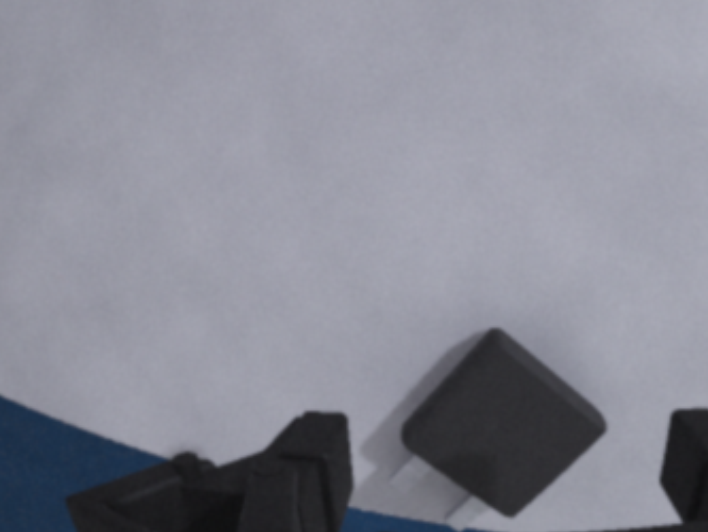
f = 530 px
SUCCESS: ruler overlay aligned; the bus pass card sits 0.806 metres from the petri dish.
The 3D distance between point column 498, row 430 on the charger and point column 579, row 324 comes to 0.037 metres.
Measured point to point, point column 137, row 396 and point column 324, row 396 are 0.069 metres apart.
